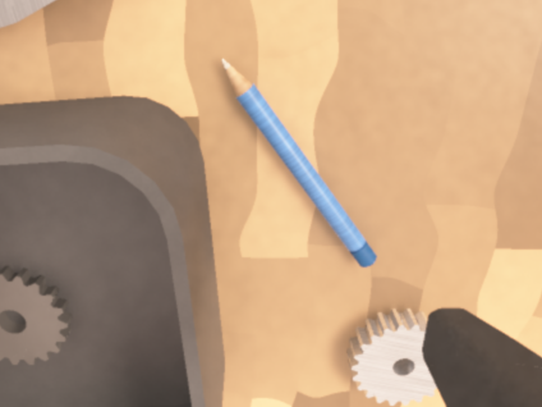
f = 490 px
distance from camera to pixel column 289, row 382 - 23.1 centimeters
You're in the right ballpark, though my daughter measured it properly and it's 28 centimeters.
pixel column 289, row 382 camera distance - 28 centimeters
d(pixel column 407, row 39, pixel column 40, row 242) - 19.3 centimeters
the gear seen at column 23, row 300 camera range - 23.9 centimeters
